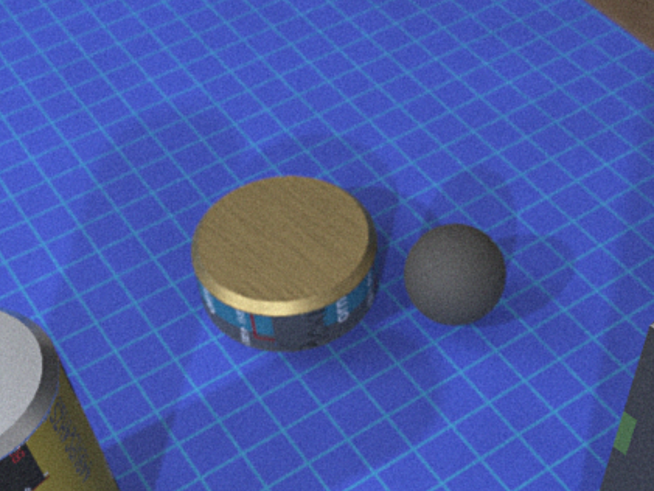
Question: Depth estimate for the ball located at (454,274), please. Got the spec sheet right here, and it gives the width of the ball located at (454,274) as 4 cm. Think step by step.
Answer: True size = 4.0 cm, as given
Edges: (404, 275), (505, 275)
Size in pixels = 505 - 404 = 101 px
Focal length ≈ 1040 px
Depth = focal length × true size / size in pixels = 1040 × 4.0 / 101 = 41.2 cm
